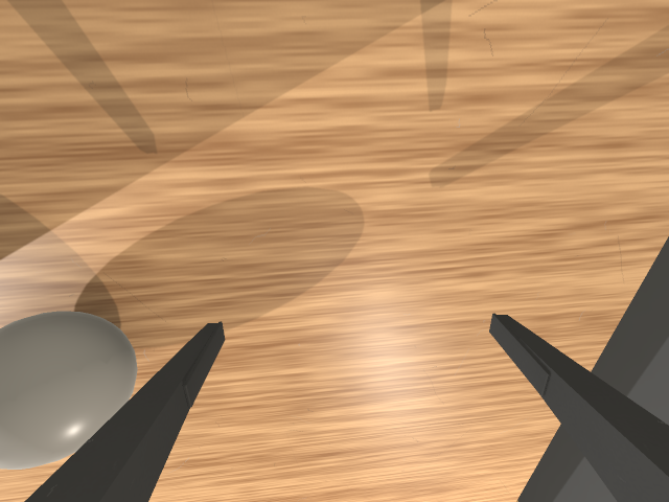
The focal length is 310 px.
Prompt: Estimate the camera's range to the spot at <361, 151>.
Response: 14 centimetres from the camera.

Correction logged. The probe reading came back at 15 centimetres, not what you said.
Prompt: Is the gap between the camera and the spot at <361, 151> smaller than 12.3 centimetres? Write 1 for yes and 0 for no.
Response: 0

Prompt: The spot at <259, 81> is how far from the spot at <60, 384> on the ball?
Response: I get 15.6 centimetres.

